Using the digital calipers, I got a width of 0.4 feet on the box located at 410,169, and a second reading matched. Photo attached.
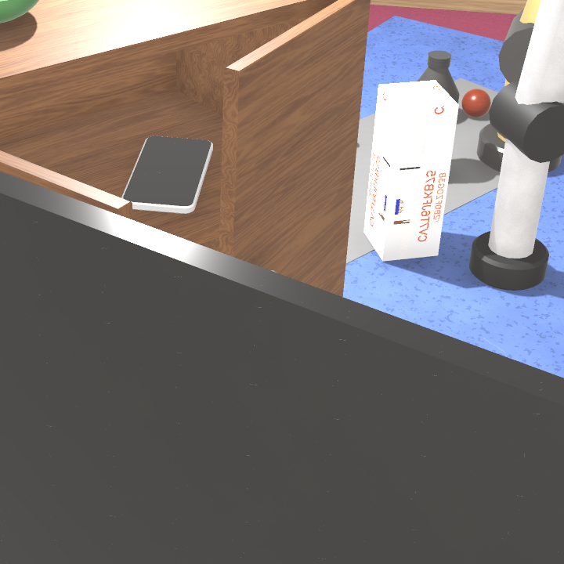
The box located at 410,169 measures 0.4 feet across.
